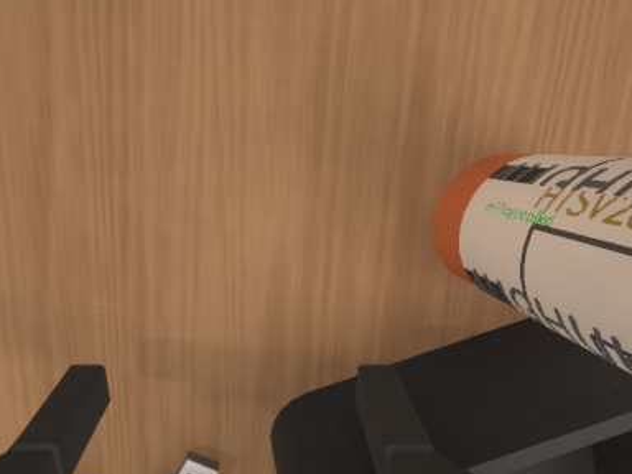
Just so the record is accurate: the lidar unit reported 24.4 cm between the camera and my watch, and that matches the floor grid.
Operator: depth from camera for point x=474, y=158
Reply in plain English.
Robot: I'd say 13.6 cm.
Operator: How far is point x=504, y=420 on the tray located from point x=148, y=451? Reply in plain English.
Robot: Looks like 11.1 cm.
